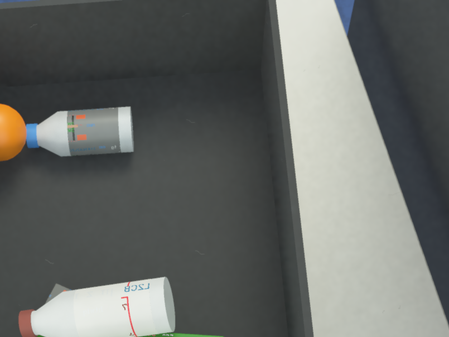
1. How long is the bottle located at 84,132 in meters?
about 0.13 m
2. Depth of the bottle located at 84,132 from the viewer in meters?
about 1.3 m
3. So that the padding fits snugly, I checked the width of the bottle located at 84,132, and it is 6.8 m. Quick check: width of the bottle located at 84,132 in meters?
Roughly 0.05 m. The 6.8 m figure must have the wrong number or unit.
